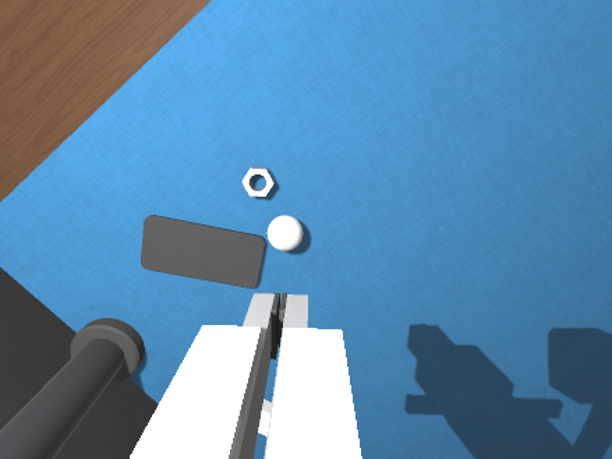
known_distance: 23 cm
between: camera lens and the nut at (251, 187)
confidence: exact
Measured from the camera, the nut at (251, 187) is 23 cm away.
